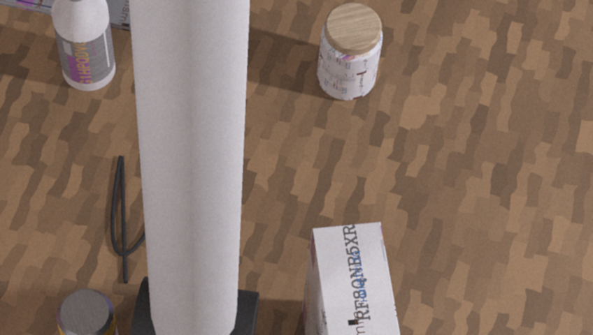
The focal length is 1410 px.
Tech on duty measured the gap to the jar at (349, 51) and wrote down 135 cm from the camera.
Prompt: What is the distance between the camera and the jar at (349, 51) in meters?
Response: 1.35 metres

